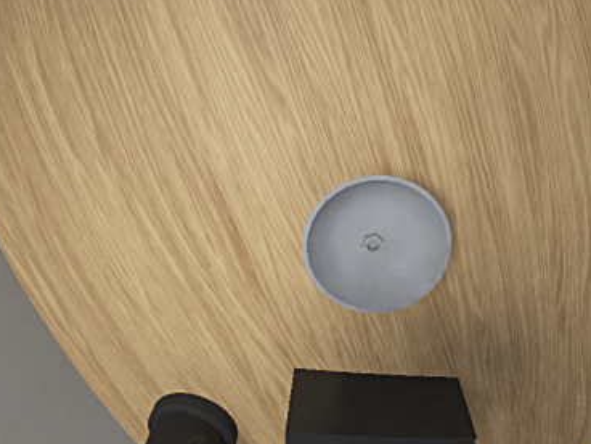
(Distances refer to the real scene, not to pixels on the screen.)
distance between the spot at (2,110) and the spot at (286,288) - 27.7 centimetres
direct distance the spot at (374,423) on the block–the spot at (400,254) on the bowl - 12.5 centimetres
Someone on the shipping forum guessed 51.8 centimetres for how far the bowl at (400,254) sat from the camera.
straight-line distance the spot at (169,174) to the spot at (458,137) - 19.6 centimetres
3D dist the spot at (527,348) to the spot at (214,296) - 26.5 centimetres
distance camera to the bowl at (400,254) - 28.1 centimetres
